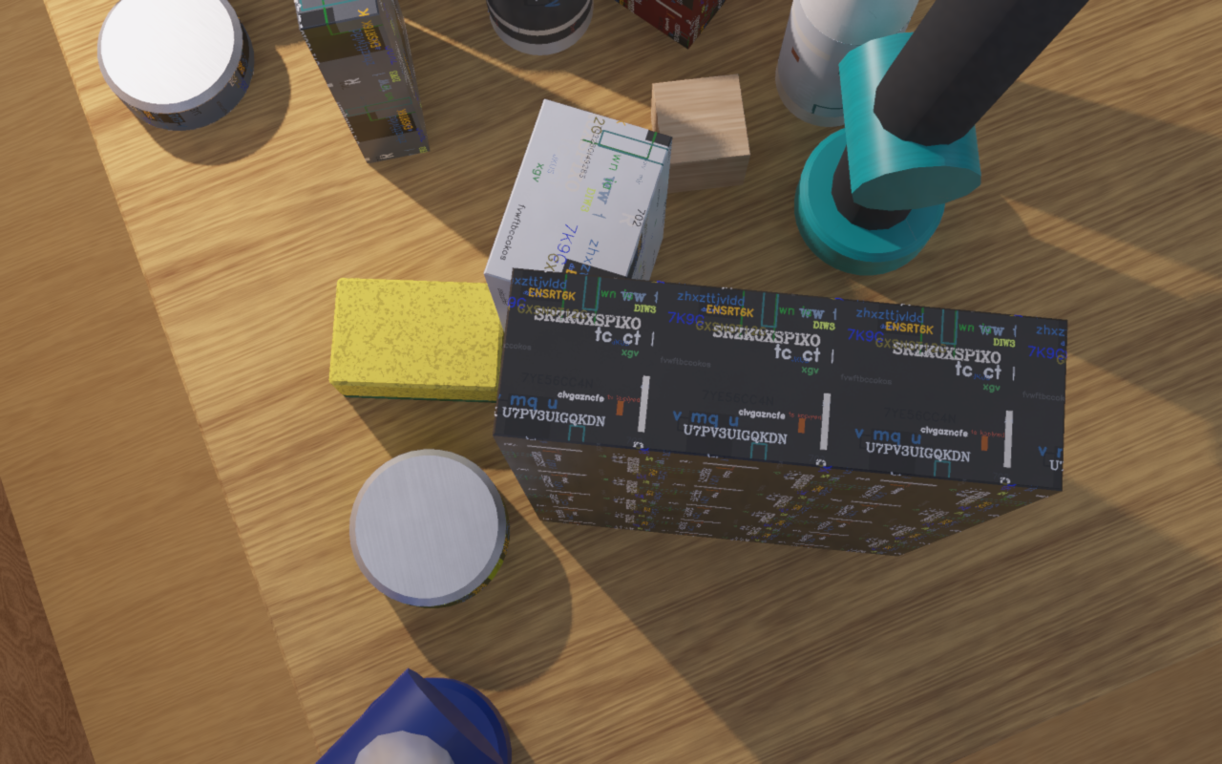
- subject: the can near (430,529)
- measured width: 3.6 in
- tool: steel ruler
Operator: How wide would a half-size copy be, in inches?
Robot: 1.8 in
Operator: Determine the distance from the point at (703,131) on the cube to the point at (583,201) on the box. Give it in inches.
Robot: 6.3 in
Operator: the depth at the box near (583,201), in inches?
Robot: 26.9 in
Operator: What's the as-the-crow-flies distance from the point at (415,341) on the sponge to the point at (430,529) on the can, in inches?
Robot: 4.4 in
